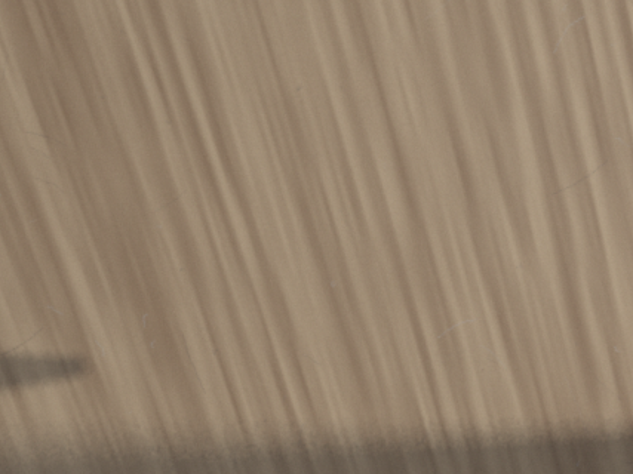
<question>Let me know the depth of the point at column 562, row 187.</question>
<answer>237 millimetres.</answer>
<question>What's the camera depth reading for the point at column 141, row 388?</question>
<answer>246 millimetres.</answer>
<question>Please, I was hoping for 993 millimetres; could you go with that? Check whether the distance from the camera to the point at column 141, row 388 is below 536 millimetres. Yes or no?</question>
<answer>Yes.</answer>
